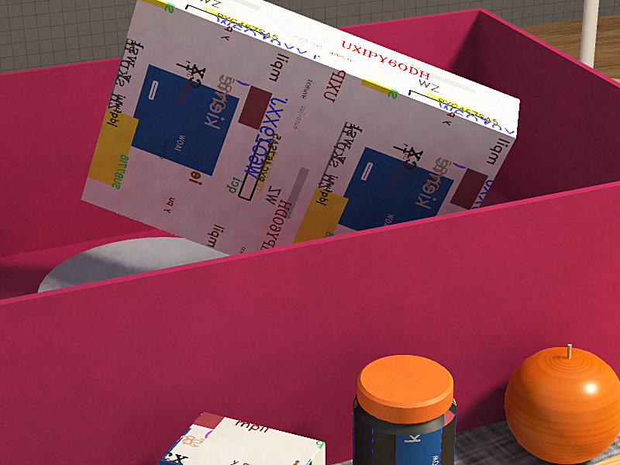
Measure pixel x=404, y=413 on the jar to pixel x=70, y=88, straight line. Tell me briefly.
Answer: 492 mm or so.
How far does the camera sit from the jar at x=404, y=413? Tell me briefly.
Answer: Somewhere near 801 mm.
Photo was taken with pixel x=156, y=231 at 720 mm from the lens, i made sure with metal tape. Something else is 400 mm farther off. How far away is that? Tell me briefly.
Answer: It works out to 1120 mm.
